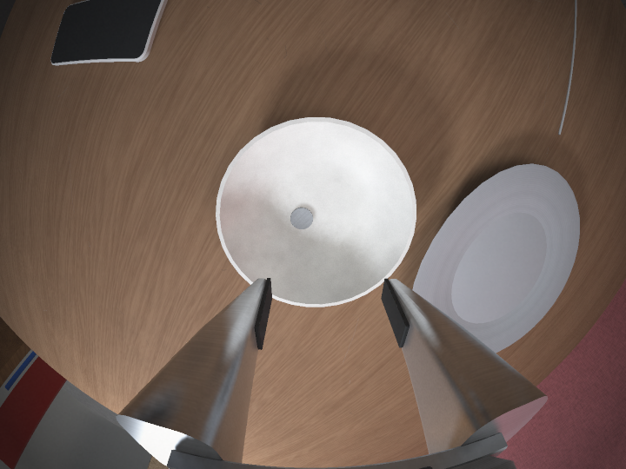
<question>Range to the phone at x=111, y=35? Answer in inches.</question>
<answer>5.3 in.</answer>
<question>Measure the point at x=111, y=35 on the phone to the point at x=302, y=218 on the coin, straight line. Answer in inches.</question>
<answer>9.6 in.</answer>
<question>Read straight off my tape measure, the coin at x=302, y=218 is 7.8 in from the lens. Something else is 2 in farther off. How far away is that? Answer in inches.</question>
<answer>9.8 in.</answer>
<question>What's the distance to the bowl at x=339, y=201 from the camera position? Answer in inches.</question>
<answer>7.7 in.</answer>
